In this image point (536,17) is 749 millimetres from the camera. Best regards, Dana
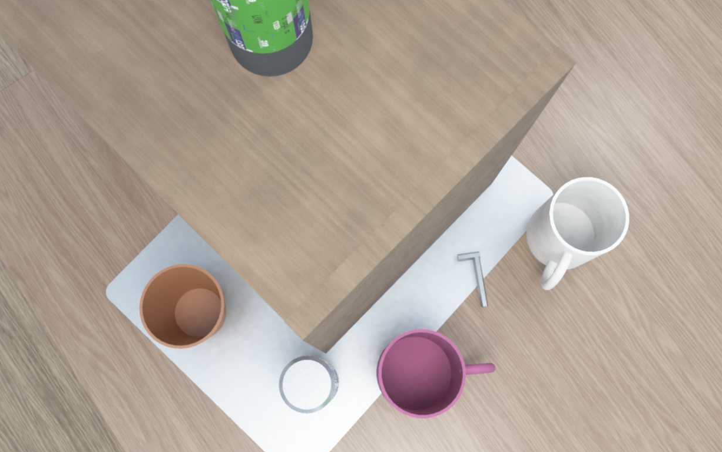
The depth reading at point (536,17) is 749 millimetres.
